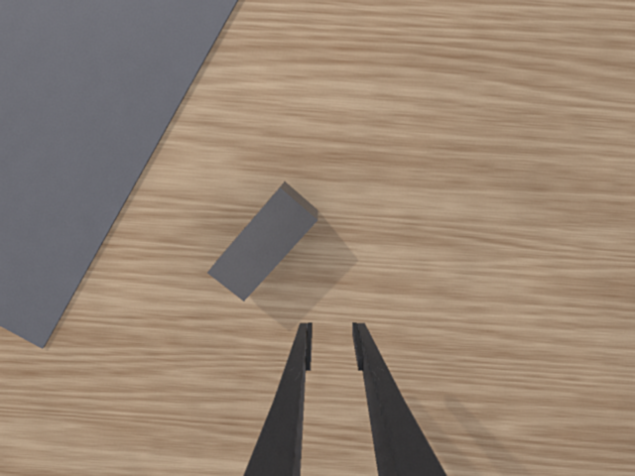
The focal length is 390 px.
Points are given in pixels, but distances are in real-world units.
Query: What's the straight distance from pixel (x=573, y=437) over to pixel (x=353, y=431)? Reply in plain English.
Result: Straight line: 14 cm.
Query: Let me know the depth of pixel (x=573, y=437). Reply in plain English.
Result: Approximately 24.8 cm.
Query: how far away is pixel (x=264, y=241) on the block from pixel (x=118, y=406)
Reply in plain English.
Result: Roughly 15.2 cm in a straight line.
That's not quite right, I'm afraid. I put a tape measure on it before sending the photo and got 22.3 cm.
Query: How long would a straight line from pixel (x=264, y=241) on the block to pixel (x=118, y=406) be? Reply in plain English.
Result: You said it's 22.3 cm.
